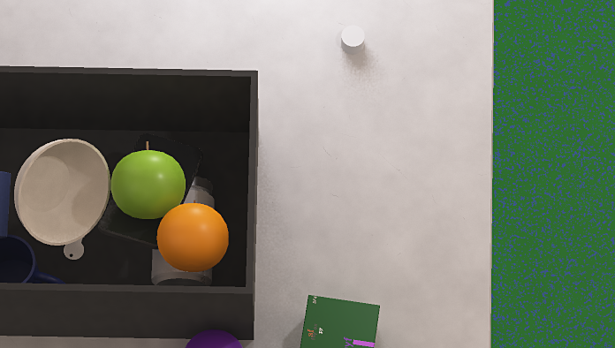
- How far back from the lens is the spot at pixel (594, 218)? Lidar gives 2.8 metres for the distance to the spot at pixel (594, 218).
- 2.8 metres
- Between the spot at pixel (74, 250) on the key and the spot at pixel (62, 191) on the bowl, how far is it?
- 0.09 metres
